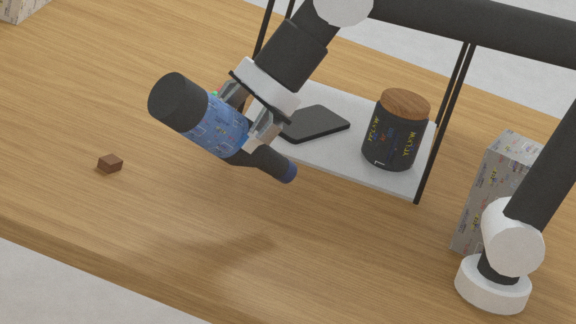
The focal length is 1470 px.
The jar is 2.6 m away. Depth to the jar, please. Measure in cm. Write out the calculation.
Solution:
Distance = 260.0 cm (given)
Answer: 260.0 cm
